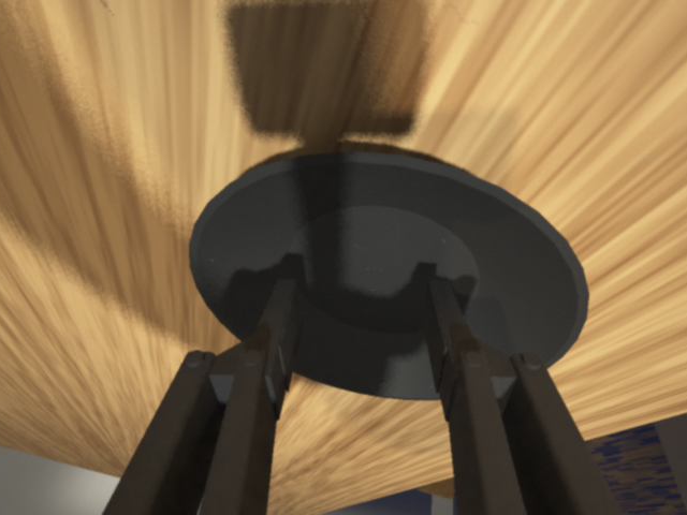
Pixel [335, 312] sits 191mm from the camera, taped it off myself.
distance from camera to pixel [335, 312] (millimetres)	191
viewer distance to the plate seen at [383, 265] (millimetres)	156
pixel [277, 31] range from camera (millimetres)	101
